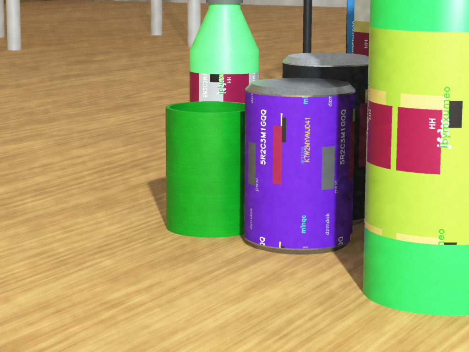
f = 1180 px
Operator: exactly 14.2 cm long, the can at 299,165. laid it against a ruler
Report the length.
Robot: 14.2 cm
